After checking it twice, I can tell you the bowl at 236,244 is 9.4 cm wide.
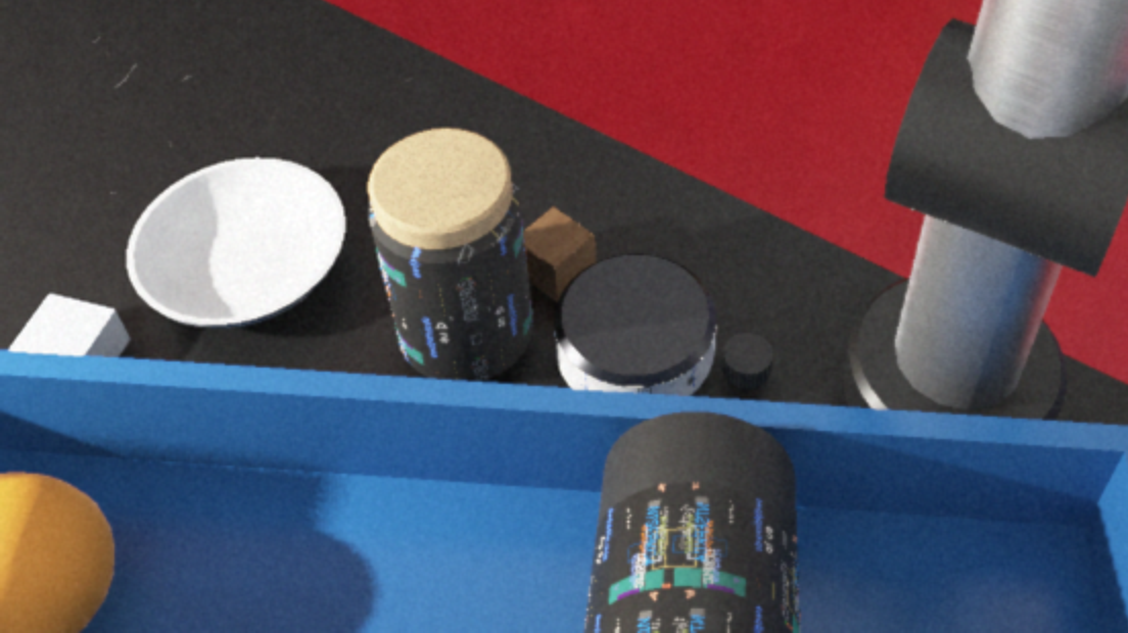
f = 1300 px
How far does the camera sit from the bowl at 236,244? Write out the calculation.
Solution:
Physical size = 9.4 cm (from the question)
Edges: (129, 270), (341, 217)
Apparent size = sqrt((341 - 129)**2 + (270 - 217)**2) = 219 px
Depth = focal length * physical size / apparent size = 1300 * 9.4 / 219 = 55.8 cm
